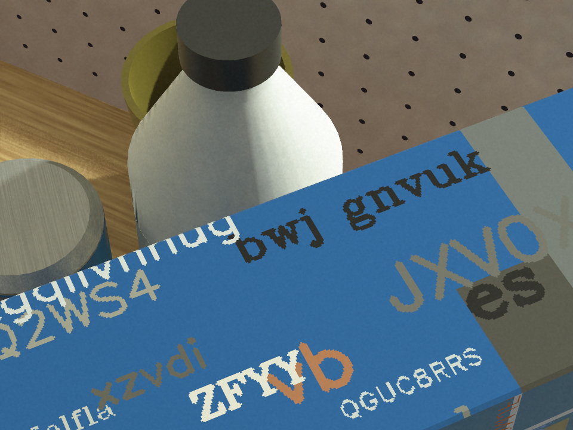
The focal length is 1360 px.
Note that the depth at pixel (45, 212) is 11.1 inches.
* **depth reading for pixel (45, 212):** 11.1 inches
